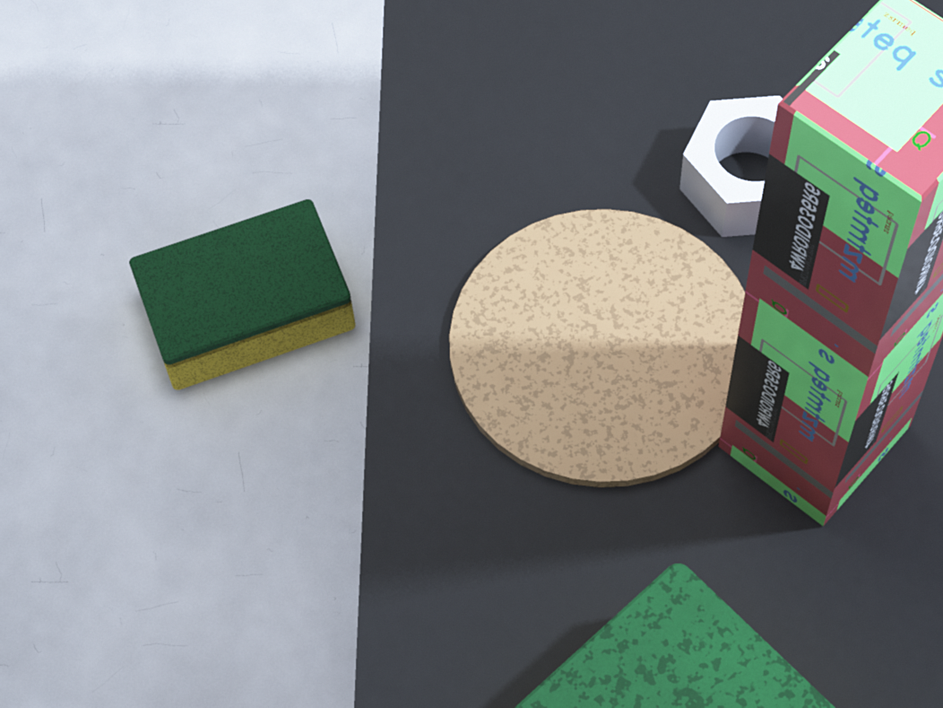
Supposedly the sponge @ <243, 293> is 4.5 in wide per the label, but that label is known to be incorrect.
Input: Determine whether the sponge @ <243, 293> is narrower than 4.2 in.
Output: Yes
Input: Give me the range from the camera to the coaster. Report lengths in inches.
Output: 24.1 in
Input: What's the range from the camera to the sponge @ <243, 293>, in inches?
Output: 35.6 in
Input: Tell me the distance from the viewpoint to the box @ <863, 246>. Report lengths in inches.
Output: 18.2 in
